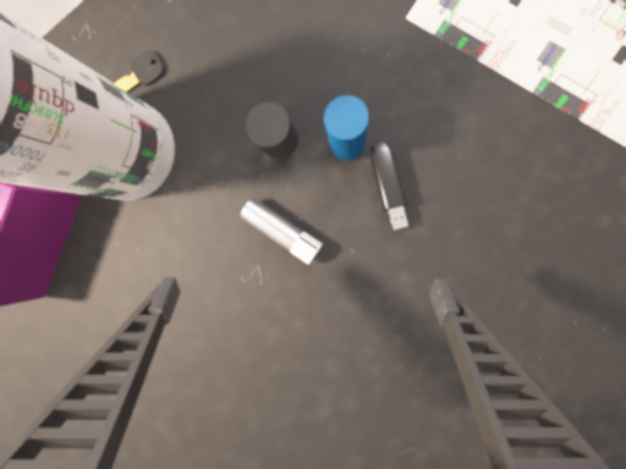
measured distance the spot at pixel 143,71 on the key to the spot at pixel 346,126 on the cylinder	0.15 m.
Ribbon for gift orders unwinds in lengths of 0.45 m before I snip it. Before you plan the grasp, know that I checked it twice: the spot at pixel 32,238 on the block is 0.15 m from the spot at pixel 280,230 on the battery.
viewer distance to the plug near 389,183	0.19 m.
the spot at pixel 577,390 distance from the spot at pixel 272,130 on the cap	0.22 m.
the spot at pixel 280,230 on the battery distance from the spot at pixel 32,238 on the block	0.15 m.
